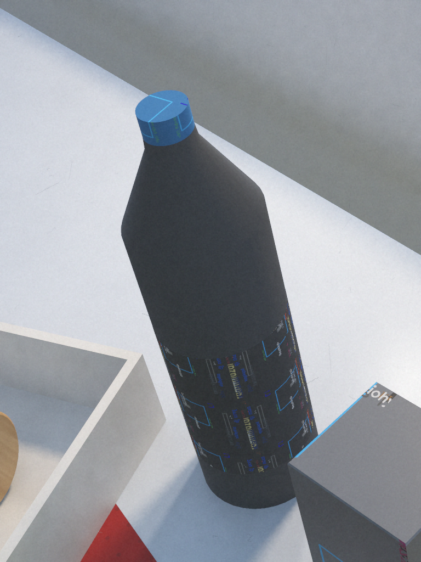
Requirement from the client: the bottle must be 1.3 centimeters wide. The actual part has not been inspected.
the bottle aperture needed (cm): 8.5
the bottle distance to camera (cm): 65.9
